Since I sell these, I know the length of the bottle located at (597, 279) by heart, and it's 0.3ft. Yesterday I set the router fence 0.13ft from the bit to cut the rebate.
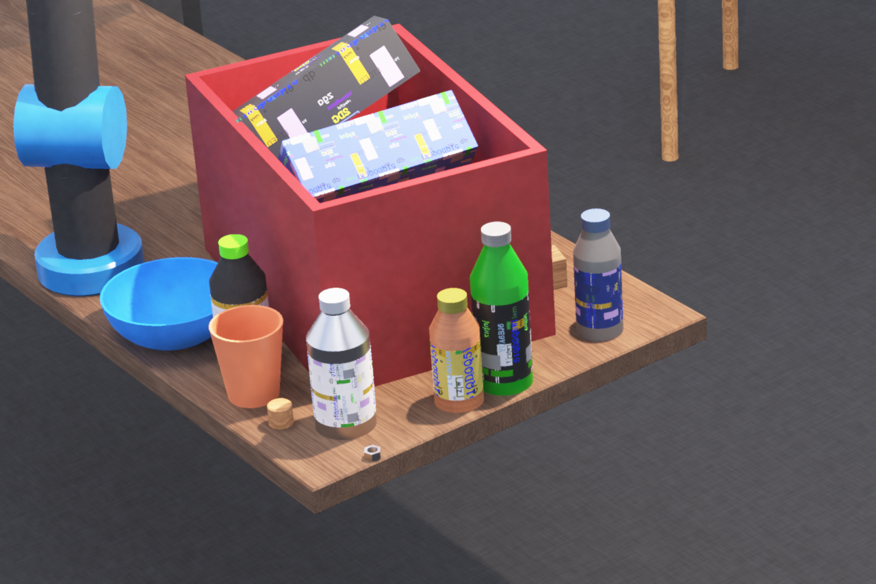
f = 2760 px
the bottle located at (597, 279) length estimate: 0.3ft
